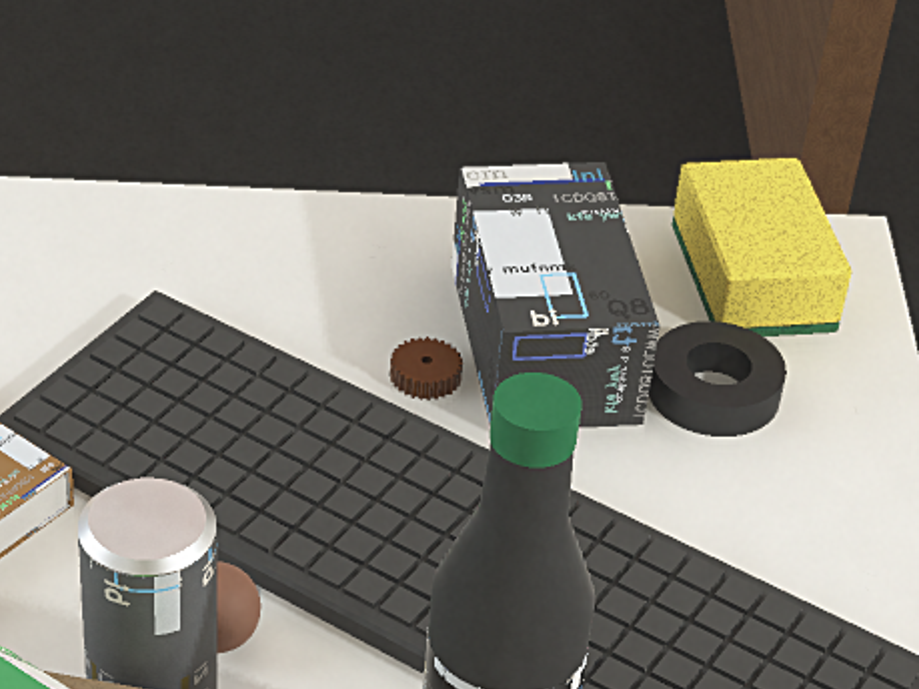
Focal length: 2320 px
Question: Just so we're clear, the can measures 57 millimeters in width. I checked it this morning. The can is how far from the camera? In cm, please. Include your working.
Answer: Actual size = 5.7 cm, as given
Edges: (81, 589), (215, 589)
Apparent size = 215 − 81 = 134 px
Distance = focal length × actual size / apparent size = 2320 × 5.7 / 134 = 98.7 cm
